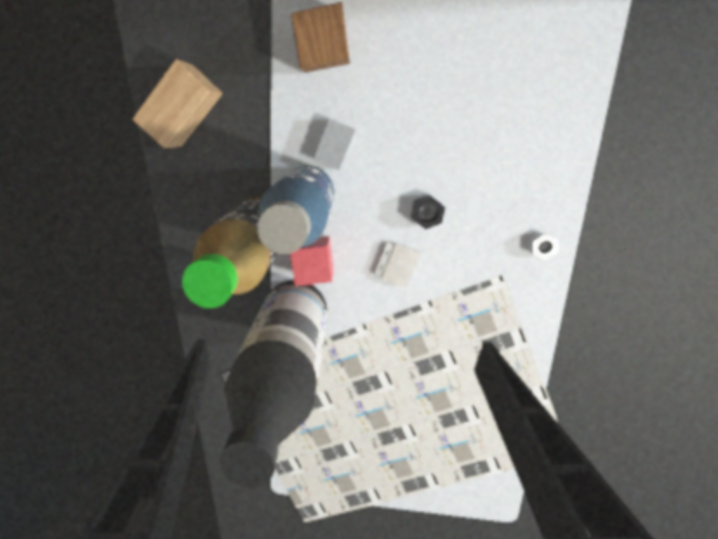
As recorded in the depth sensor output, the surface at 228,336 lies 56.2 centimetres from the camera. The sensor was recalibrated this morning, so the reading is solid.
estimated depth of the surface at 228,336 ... 56.2 centimetres
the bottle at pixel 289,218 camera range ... 31.7 centimetres
